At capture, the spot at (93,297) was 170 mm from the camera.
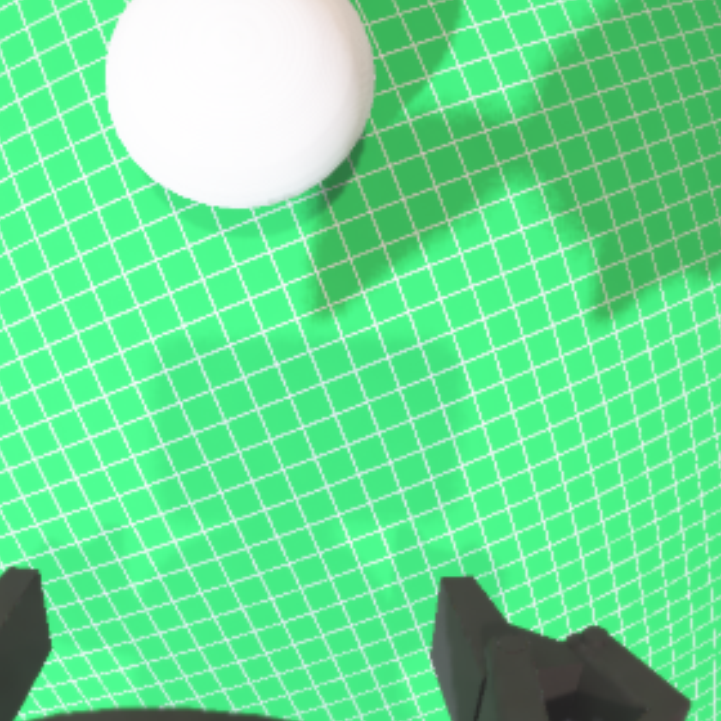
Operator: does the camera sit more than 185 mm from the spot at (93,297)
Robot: no
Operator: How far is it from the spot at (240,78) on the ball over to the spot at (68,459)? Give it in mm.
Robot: 123 mm
